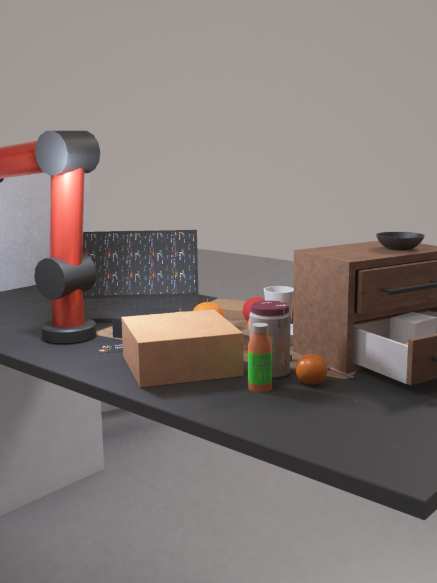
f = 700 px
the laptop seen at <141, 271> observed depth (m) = 2.13
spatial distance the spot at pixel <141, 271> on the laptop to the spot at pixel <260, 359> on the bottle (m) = 0.87
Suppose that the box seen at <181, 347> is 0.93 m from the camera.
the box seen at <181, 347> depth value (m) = 0.93
